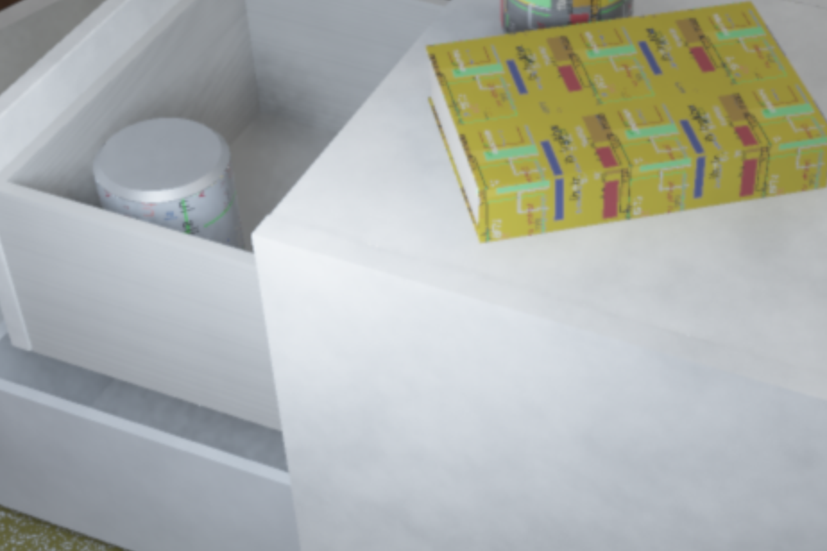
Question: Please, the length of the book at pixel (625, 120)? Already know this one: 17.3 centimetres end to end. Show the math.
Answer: True size = 17.3 cm, as given
Answer: 17.3 cm
